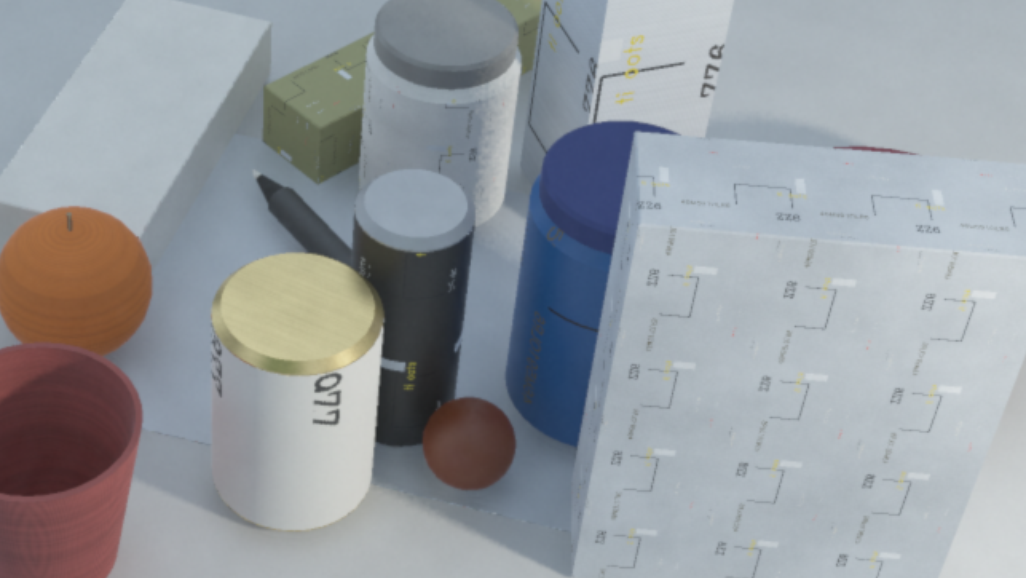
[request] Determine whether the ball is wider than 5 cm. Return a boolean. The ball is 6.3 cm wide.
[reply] true
